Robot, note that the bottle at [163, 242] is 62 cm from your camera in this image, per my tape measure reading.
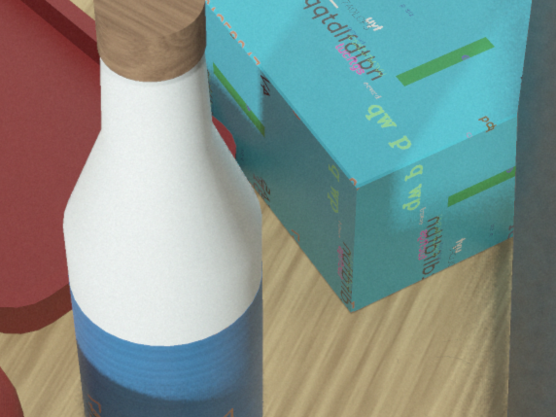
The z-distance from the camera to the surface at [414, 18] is 79.8 cm.
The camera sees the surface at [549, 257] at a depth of 49.3 cm.
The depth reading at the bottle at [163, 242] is 62 cm.
